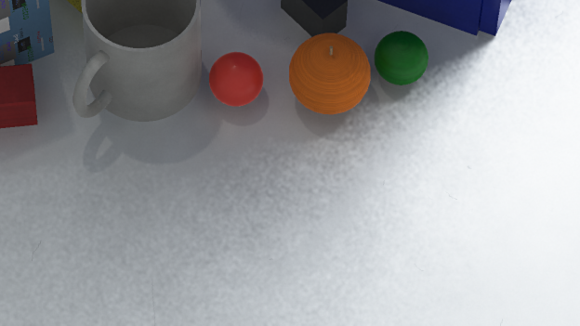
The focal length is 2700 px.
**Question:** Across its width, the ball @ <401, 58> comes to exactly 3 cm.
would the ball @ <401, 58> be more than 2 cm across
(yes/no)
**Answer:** Yes

